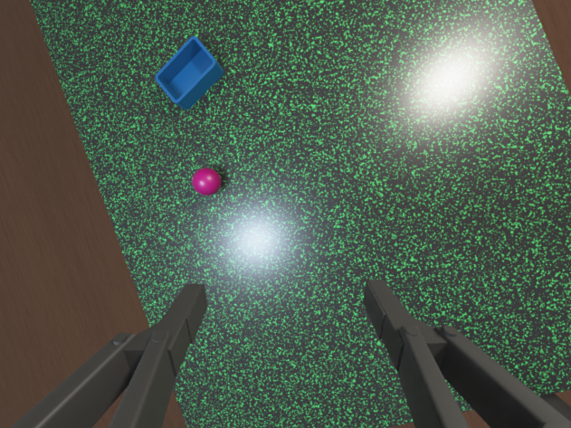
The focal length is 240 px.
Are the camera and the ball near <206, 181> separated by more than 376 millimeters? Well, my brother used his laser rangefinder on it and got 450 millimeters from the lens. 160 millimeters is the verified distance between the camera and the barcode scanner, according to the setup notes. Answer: Yes.
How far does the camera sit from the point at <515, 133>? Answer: 408 millimeters.
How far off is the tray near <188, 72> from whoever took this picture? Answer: 496 millimeters.
